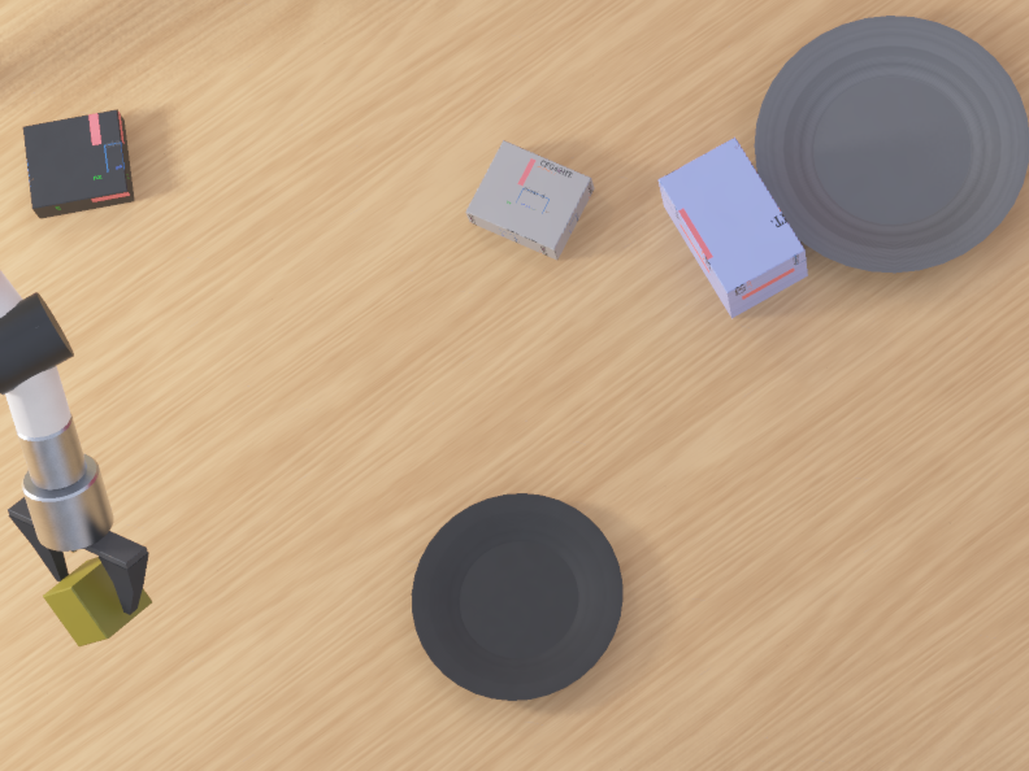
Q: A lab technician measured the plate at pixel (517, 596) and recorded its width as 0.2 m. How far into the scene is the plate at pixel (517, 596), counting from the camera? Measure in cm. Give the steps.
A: Actual size = 20.0 cm (as stated)
Endpoints: (412, 597), (622, 597)
Size in pixels = 622 - 412 = 210 px
Focal length ≈ 3180 px
Depth = focal length * actual size / size in pixels = 3180 * 20.0 / 210 = 302.9 cm
